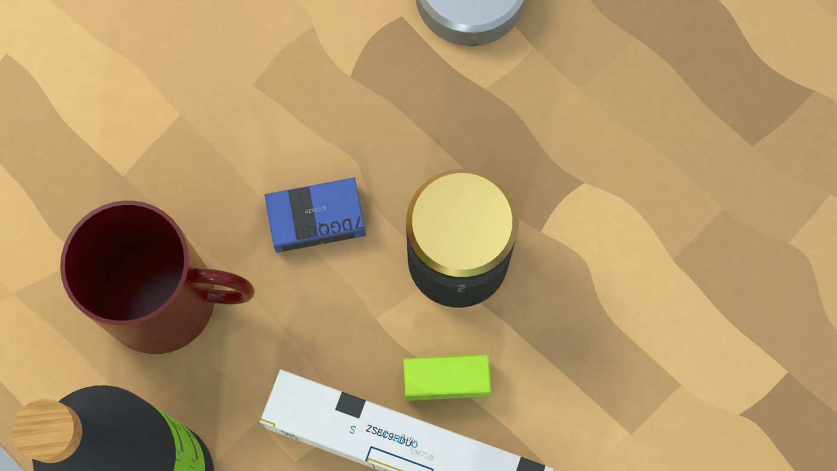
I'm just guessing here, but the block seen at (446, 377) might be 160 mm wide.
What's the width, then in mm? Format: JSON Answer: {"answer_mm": 29}
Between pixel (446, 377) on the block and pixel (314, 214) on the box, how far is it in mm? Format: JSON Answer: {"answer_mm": 153}
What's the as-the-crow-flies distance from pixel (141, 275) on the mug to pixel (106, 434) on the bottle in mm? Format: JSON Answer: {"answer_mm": 274}
